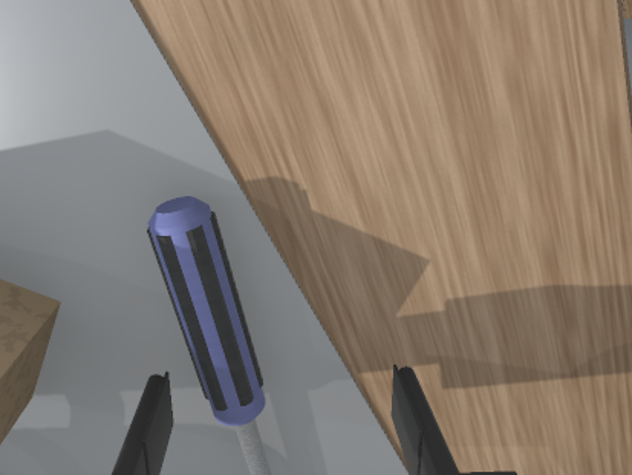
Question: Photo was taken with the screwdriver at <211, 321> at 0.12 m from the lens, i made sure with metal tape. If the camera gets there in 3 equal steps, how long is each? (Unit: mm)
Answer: 40 millimeters

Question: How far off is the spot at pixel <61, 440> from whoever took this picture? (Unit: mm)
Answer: 155 millimeters

